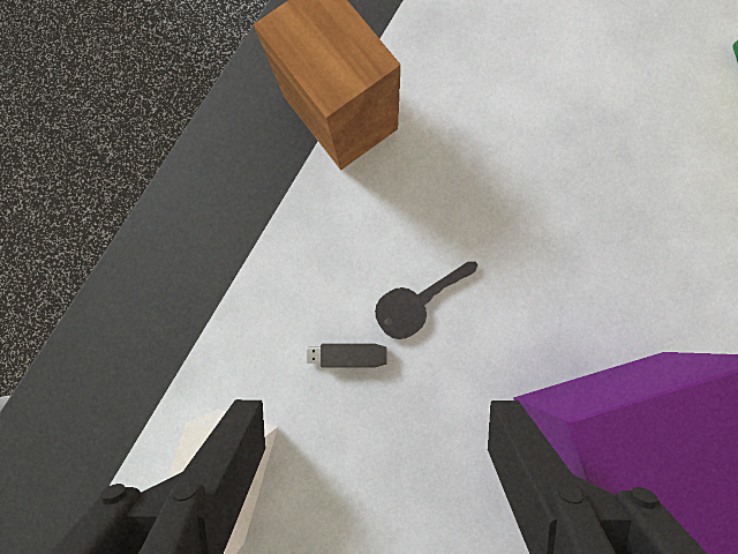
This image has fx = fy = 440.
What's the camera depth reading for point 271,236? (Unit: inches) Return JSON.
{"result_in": 8.9}

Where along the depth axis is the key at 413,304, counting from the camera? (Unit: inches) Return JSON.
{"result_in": 8.4}

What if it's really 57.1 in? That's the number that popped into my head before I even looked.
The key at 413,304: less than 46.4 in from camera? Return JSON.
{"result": true}

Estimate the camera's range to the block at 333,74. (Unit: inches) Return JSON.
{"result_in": 7}

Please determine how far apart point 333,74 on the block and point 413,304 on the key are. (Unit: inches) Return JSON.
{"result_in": 4.3}

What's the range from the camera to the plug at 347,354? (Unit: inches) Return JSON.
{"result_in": 8.2}

